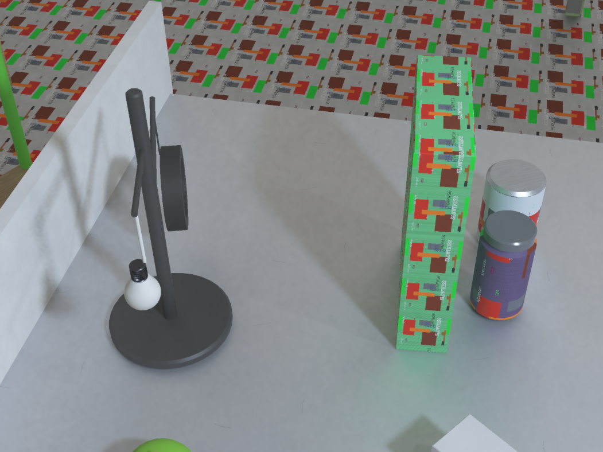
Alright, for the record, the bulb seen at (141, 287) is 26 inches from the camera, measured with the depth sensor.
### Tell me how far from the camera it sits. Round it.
26 inches

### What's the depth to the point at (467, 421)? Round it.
about 27 inches

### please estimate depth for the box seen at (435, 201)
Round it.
about 27 inches

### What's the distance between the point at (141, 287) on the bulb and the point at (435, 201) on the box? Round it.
about 9 inches

